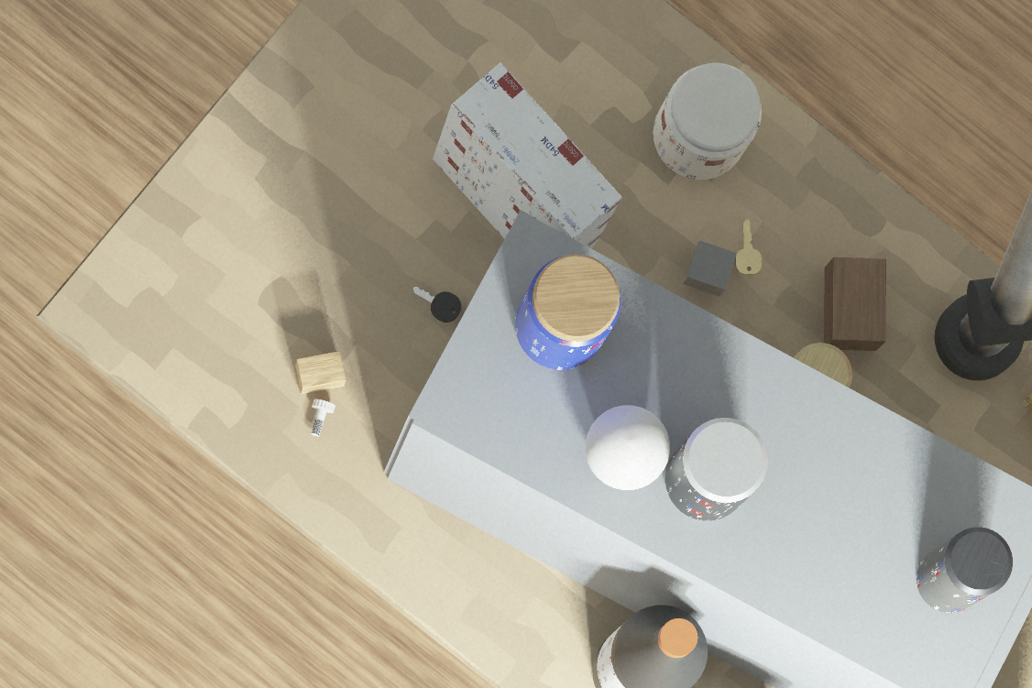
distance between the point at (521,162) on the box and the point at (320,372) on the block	0.29 metres
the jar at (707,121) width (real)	0.08 metres
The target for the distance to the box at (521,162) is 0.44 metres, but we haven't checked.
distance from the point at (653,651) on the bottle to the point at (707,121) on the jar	0.49 metres
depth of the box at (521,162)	3.73 metres
